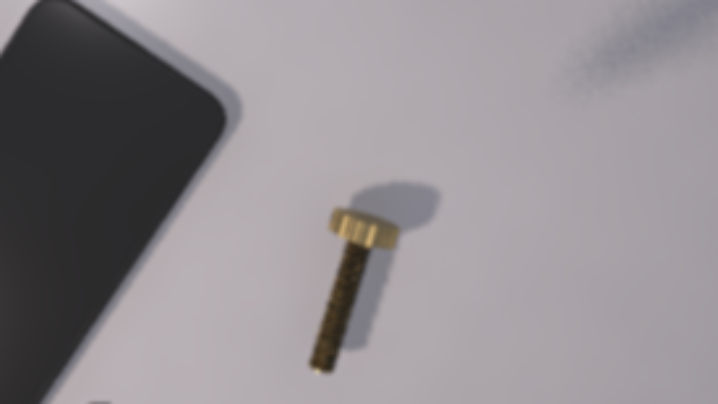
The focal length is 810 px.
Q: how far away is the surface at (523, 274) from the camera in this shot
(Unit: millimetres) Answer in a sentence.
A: I'd say 295 millimeters.
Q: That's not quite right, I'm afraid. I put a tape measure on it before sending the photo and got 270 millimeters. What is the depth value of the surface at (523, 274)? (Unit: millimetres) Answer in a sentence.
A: You said it's 270 millimeters.
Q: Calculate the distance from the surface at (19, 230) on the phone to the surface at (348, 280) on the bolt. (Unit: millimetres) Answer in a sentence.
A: It comes to 103 millimeters.
